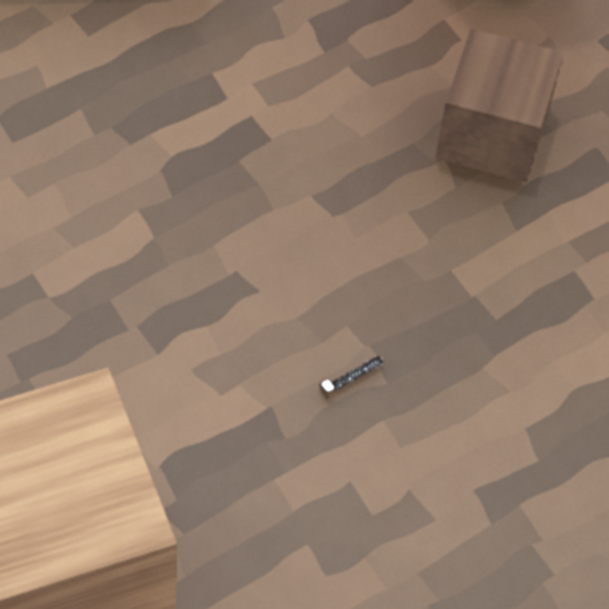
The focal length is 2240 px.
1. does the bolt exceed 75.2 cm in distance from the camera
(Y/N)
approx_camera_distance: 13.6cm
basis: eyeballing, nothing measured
N
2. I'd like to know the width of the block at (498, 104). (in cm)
2.7 cm
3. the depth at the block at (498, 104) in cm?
62.4 cm
